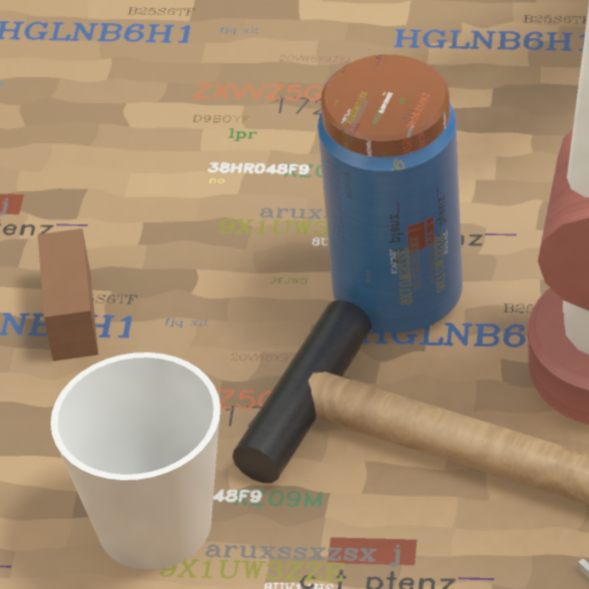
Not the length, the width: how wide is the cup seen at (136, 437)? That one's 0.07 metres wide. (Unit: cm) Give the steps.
True span = 7.0 cm (as stated)
There's nothing to calculate: the width is 7.0 cm.
